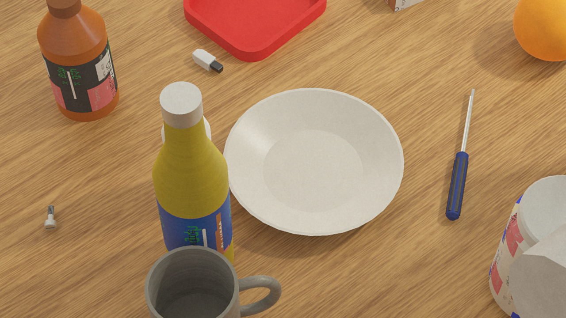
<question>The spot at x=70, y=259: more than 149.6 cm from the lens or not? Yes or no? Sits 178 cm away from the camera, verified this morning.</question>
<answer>Yes</answer>
